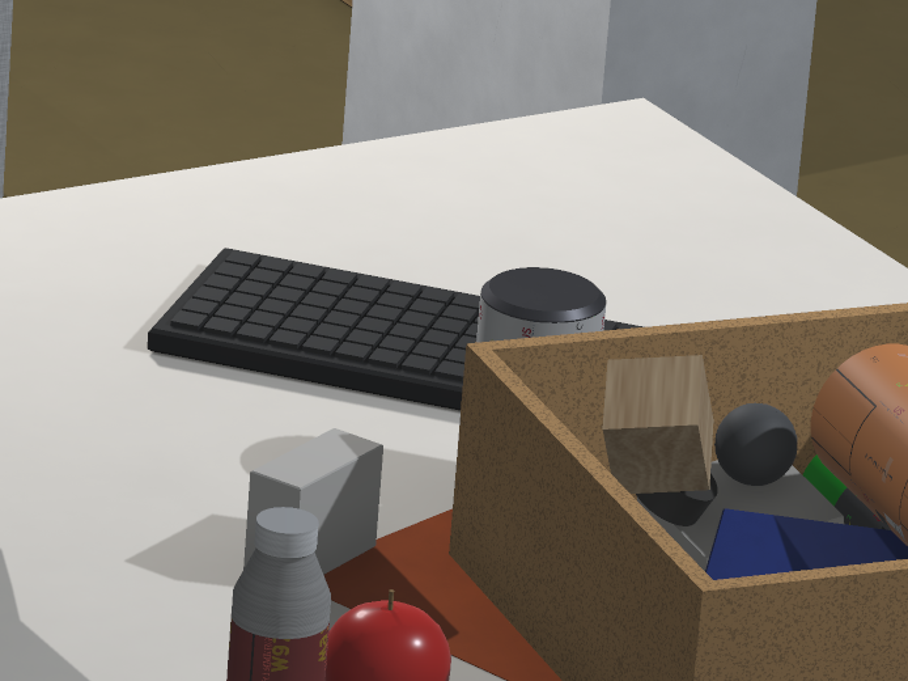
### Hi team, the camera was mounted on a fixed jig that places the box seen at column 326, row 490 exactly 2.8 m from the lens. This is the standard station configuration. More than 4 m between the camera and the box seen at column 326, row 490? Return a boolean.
false

